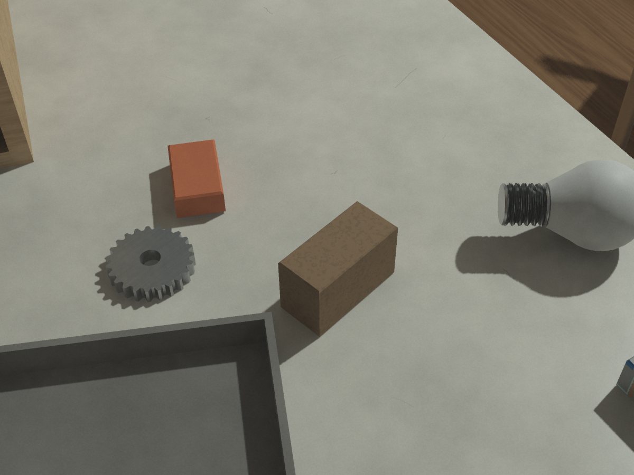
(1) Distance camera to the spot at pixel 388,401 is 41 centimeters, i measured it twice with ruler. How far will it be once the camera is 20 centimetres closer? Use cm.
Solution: 21 centimetres
